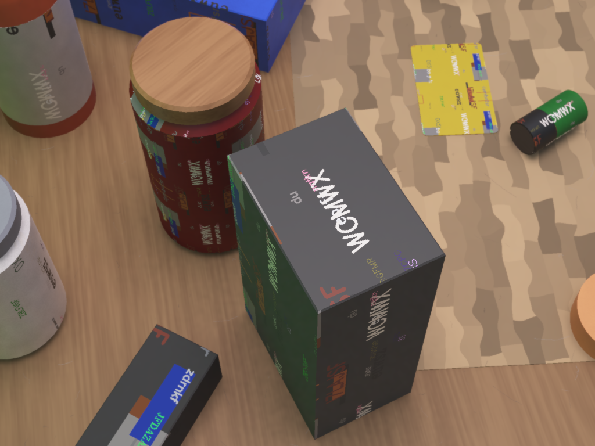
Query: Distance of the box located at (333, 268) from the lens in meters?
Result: 0.425m
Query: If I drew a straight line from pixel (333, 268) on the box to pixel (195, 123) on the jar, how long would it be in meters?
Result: 0.131m
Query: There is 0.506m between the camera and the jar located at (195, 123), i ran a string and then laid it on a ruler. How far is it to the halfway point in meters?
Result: 0.253m
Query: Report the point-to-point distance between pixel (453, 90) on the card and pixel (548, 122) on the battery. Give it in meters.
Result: 0.079m
